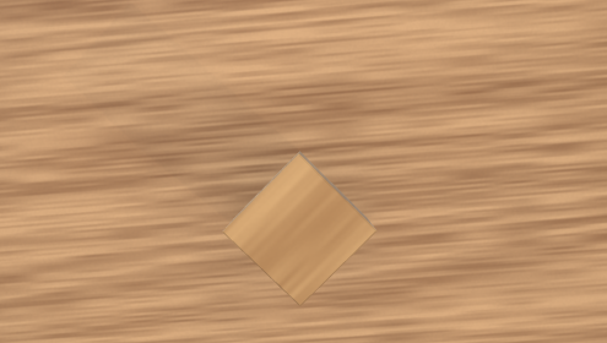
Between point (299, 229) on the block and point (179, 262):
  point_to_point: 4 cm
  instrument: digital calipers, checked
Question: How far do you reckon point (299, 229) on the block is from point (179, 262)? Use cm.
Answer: 4

